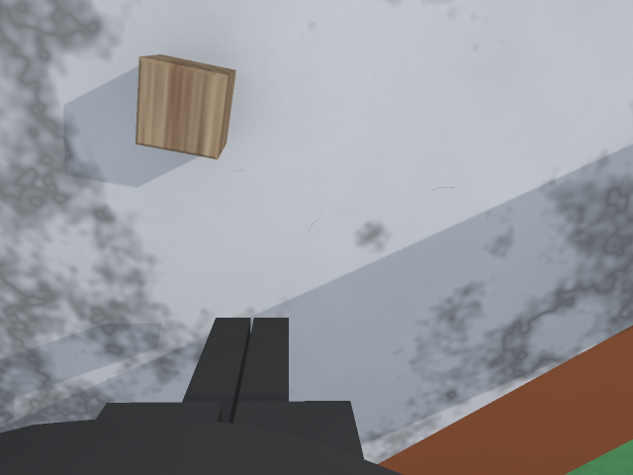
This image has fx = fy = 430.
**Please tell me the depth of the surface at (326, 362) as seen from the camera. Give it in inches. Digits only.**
6.9

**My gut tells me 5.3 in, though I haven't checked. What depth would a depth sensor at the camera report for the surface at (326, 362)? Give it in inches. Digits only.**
6.9

